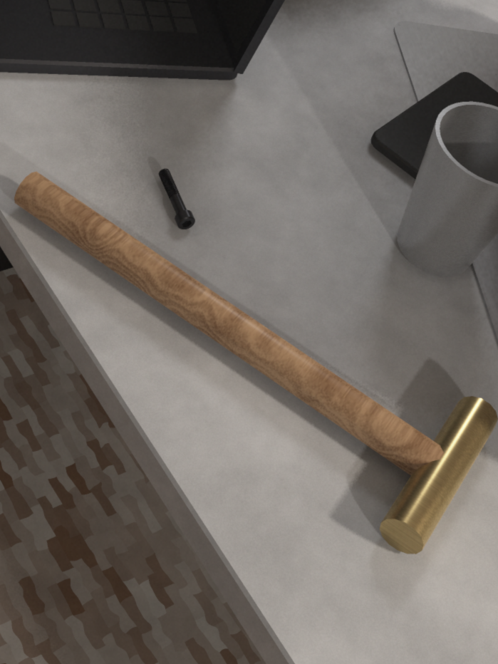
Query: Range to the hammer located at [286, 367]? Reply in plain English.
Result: It's 63 cm away.
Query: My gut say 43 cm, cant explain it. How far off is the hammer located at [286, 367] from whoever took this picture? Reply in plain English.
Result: Its depth is about 63 cm.
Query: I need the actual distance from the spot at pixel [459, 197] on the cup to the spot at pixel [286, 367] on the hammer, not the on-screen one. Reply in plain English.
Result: Looks like 16 cm.
